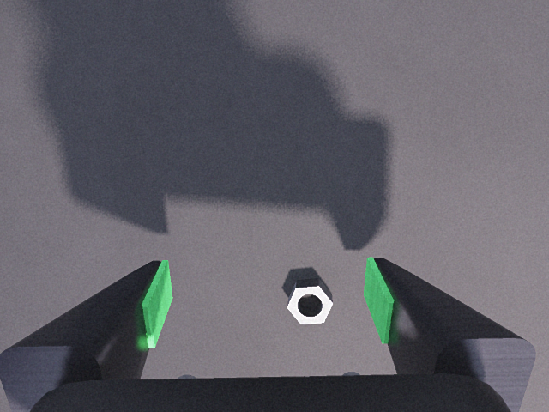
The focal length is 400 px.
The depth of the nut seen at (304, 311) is 16.7 cm.
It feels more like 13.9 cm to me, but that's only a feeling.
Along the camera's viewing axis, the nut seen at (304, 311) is 16.7 cm out.
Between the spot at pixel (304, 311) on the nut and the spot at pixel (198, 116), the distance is 9 cm.
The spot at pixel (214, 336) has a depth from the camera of 17.9 cm.
